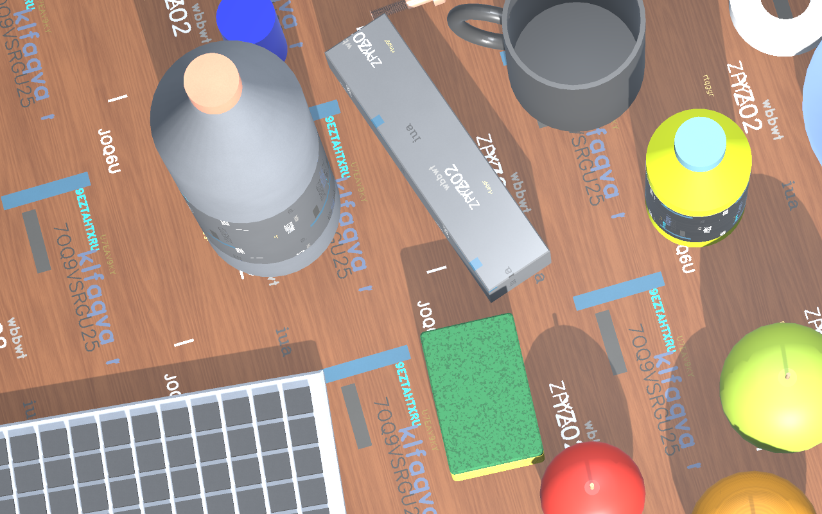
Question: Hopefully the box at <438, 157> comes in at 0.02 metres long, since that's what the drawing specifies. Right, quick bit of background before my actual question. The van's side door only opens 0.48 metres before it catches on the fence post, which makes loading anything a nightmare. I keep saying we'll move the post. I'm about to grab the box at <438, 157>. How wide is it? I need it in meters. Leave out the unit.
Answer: 0.05

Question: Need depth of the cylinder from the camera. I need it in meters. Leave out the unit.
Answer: 2.07

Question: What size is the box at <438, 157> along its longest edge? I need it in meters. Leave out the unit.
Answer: 0.19

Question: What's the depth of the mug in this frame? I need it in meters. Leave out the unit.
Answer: 2.13

